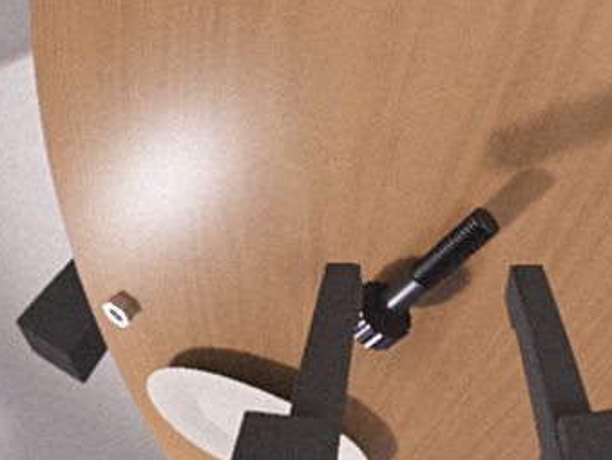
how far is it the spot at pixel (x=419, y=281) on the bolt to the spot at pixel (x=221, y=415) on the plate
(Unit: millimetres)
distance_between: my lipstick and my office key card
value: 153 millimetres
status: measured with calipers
332
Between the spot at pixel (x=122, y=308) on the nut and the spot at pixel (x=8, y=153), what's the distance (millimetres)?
1958
